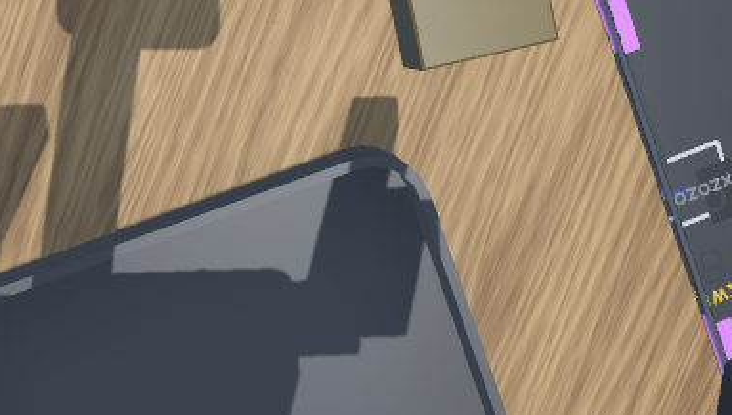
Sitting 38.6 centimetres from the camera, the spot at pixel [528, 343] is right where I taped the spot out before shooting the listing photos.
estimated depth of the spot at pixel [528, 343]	38.6 centimetres
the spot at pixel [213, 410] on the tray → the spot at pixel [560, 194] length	13.3 centimetres
